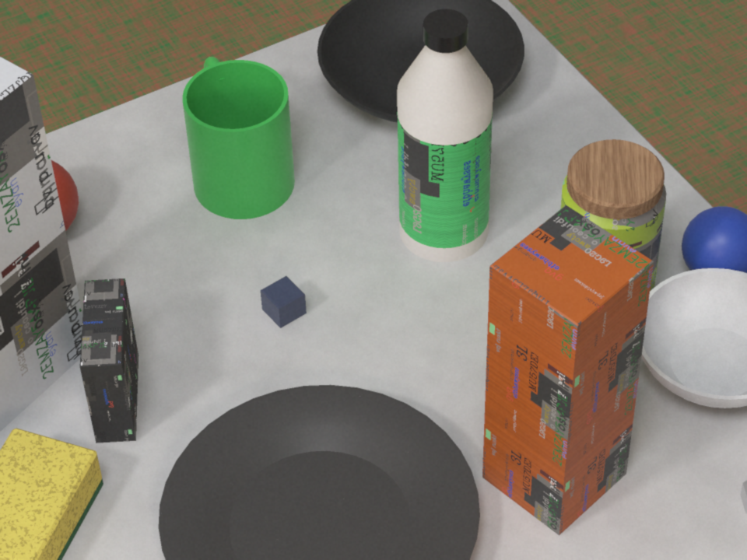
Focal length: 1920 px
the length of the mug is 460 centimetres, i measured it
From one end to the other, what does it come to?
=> I think there's been a mix-up: it looks like 11.8 centimetres, not 460 centimetres.
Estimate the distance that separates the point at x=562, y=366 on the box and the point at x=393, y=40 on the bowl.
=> Roughly 50.9 centimetres in a straight line.
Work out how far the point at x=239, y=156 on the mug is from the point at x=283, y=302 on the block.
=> Roughly 11.6 centimetres in a straight line.
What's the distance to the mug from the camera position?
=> 138.7 centimetres, roughly.
